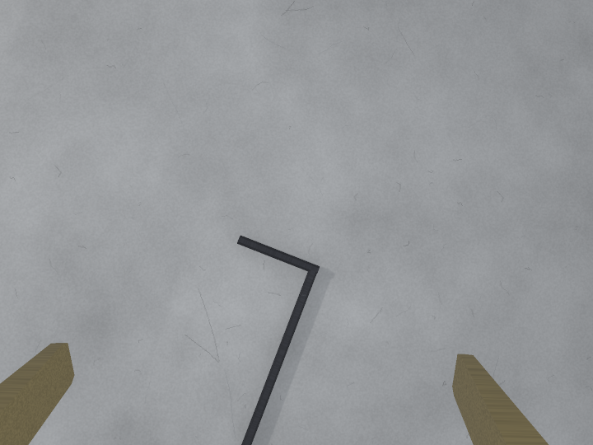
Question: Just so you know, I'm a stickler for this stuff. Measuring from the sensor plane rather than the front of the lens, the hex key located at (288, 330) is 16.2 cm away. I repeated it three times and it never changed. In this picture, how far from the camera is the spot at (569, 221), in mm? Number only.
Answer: 175

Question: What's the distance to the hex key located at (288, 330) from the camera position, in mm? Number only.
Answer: 162

